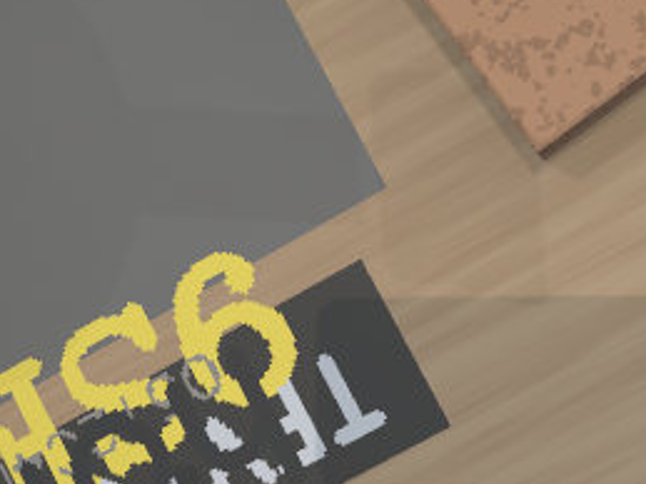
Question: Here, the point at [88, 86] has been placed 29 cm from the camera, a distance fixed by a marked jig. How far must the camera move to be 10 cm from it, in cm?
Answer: 19 cm

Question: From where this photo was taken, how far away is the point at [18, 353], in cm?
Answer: approximately 29.5 cm

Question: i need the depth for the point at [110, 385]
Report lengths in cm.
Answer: approximately 28.9 cm

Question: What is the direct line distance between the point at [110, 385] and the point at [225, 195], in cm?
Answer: approximately 5.5 cm

